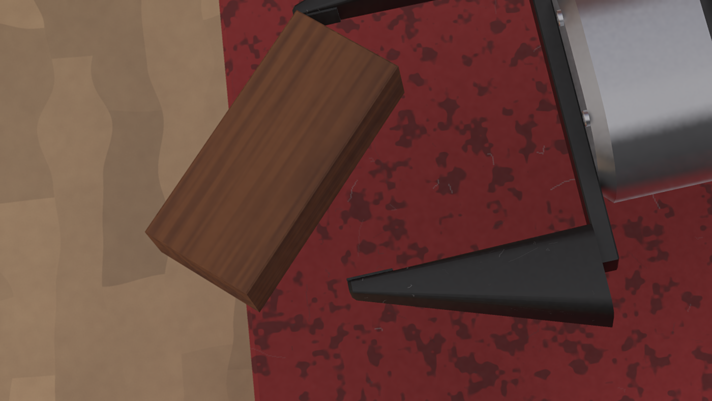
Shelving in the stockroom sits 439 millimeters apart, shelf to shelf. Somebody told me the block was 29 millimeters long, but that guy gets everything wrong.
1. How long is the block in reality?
89 millimeters
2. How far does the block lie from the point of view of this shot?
508 millimeters
